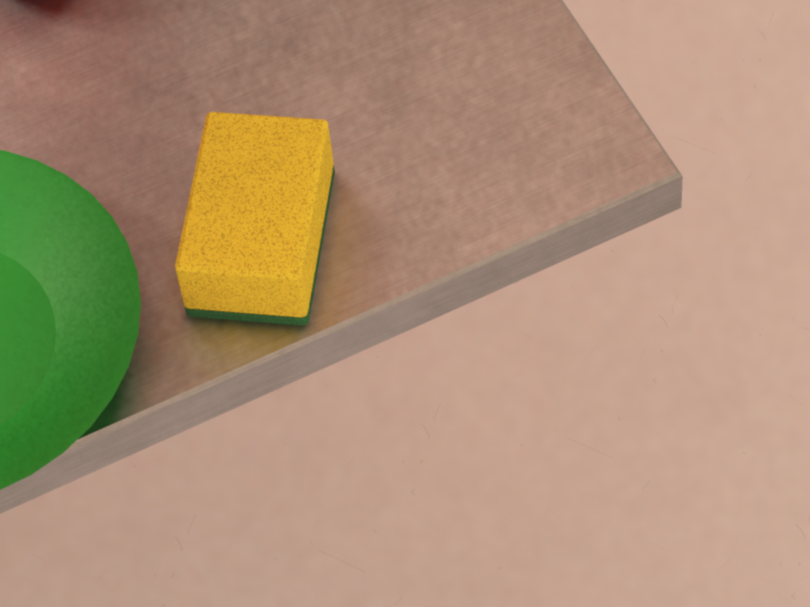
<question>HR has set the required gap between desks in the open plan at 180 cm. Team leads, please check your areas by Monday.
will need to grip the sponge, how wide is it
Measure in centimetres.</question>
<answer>6 cm</answer>
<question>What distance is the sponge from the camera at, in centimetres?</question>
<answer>125 cm</answer>
